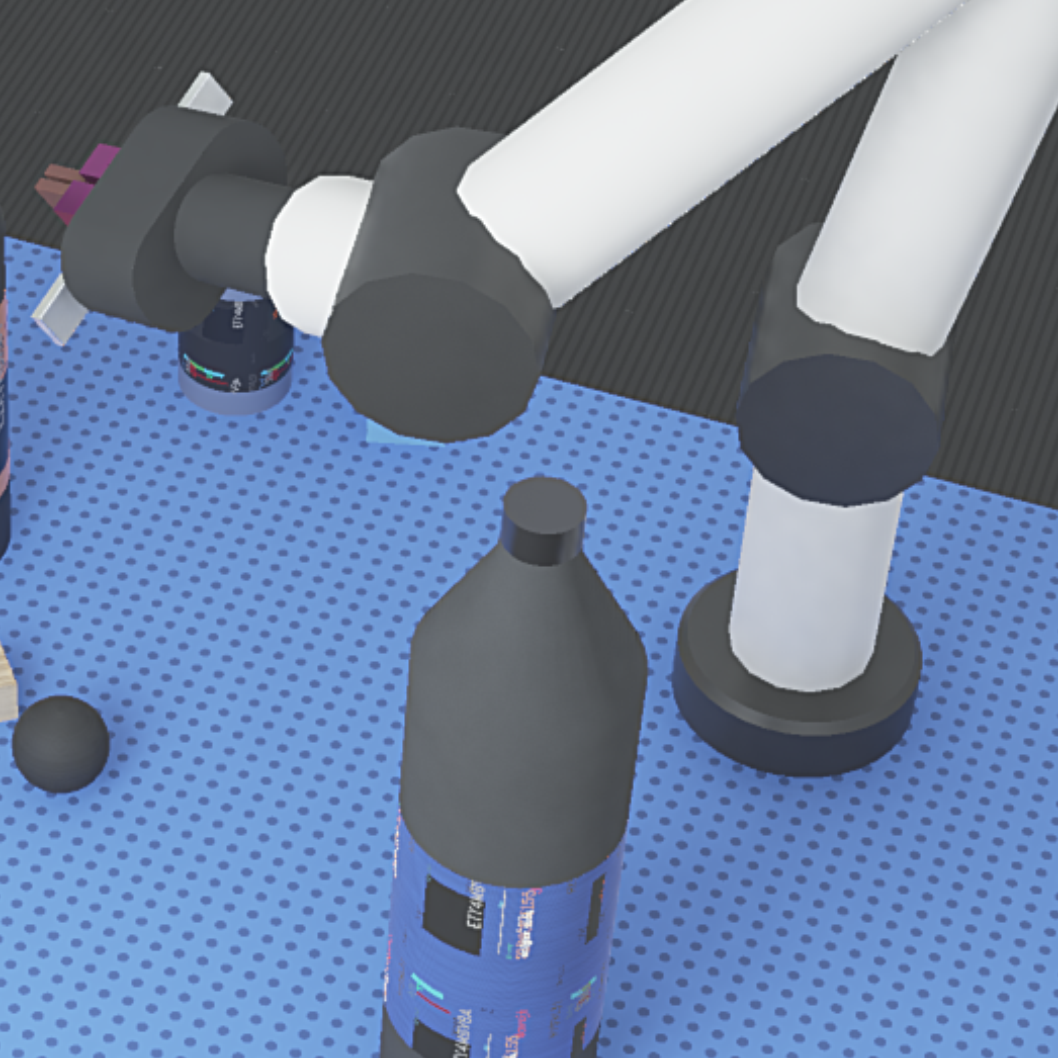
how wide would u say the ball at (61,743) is 0.04 meters
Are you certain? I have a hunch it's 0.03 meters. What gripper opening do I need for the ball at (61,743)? 0.04 meters
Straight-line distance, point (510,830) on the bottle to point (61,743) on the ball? 0.29 meters
